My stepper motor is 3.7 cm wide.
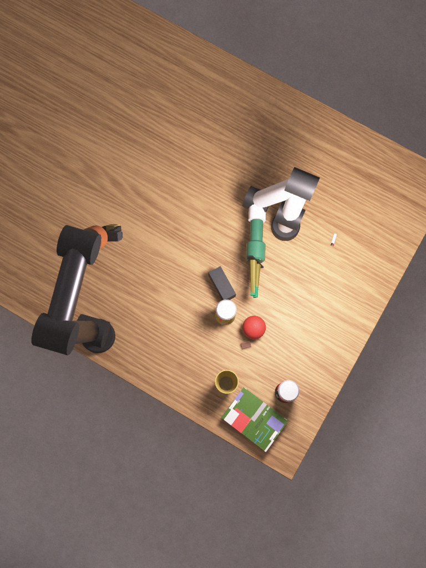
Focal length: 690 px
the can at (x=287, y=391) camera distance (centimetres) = 212
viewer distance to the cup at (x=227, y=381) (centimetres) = 224
